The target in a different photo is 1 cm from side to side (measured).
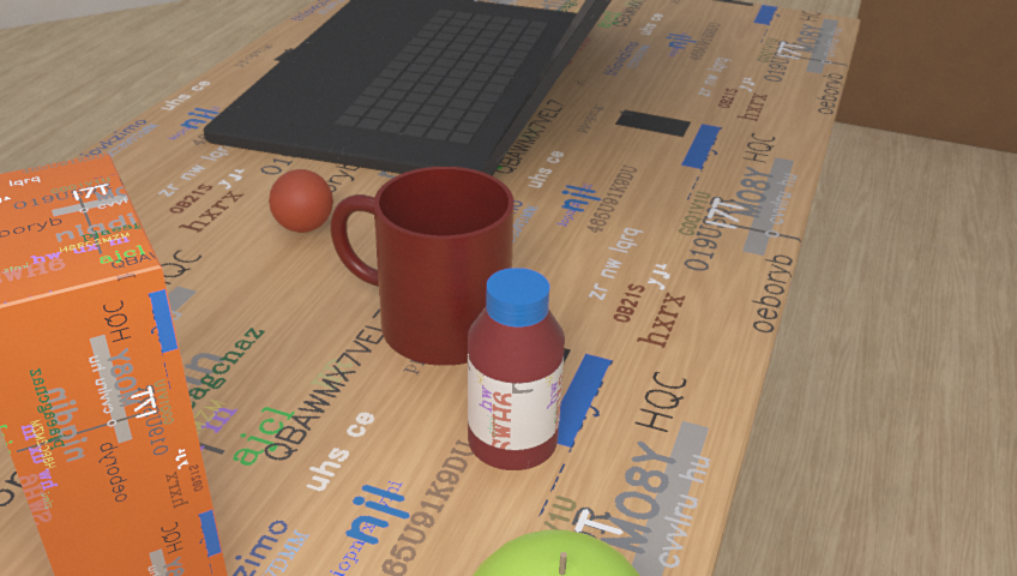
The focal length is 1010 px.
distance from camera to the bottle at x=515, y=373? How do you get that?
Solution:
Physical span ≈ 4.6 cm
Edges: (468, 369), (561, 369)
Span in the image = 561 − 468 = 93 px
Depth = focal length × physical span / span in the image = 1010 × 4.6 / 93 = 50.0 cm
